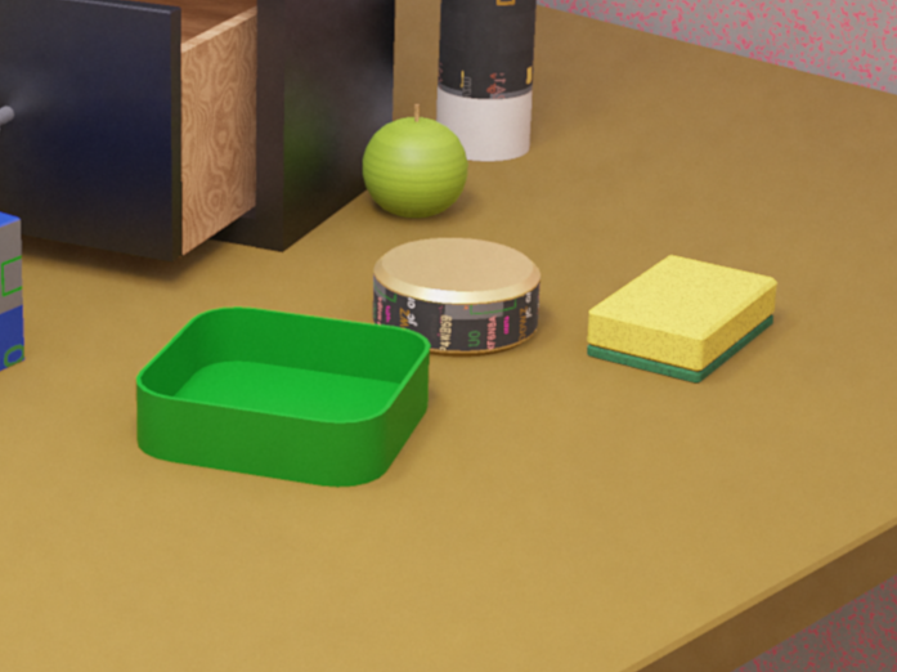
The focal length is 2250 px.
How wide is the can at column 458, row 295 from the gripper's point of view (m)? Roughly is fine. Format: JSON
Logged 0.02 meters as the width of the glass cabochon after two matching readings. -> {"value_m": 0.08}
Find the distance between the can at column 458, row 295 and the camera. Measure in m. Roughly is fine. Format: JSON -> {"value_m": 1.11}
